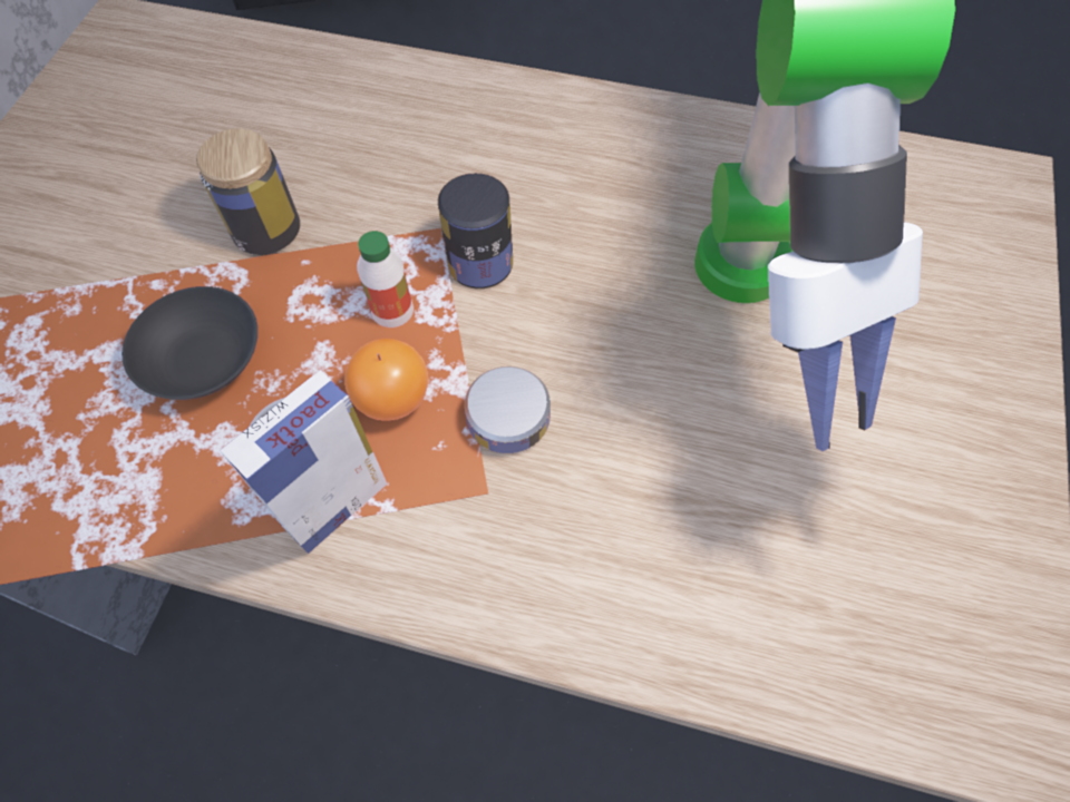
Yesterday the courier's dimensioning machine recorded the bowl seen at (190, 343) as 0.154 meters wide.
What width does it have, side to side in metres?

0.154

